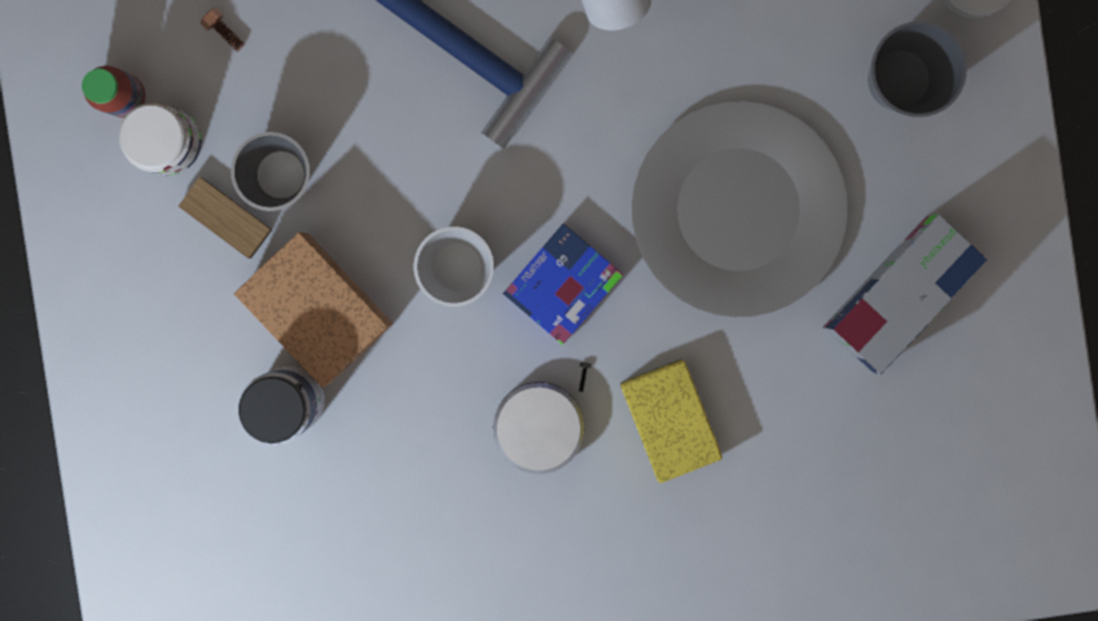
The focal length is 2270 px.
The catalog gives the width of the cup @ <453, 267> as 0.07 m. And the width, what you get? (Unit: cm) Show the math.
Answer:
Actual size ≈ 7.0 cm (as stated)
Answer: 7.0 cm
